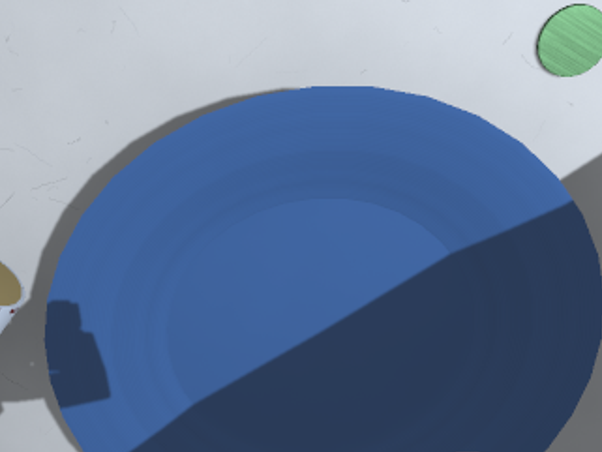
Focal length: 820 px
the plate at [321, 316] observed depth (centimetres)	34.2
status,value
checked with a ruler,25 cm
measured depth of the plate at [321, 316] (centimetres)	25
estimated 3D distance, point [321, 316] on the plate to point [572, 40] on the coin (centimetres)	10.1
